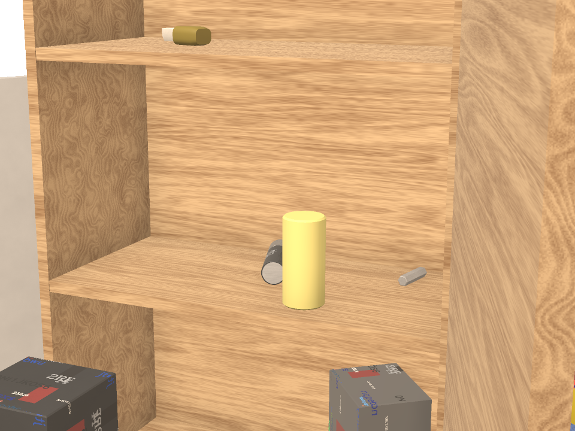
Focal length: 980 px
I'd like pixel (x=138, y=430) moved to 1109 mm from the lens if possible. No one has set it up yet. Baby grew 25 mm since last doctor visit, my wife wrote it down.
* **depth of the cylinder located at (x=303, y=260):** 749 mm
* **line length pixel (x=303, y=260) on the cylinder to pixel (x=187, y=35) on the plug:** 213 mm
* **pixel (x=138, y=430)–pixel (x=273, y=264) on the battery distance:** 285 mm
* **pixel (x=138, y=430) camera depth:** 992 mm
